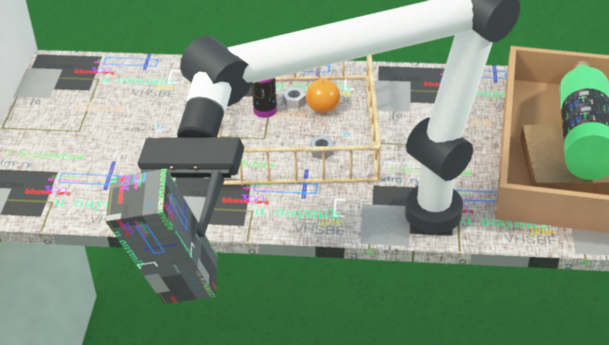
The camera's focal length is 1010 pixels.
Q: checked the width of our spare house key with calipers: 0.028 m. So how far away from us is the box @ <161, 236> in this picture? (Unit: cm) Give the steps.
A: Actual size ~ 9.7 cm
Edges: (130, 256), (195, 218)
Size in the image = sqrt((195 - 130)**2 + (256 - 218)**2) = 75 px
Depth = focal length * actual size / size in the image = 1010 * 9.7 / 75 = 130.6 cm
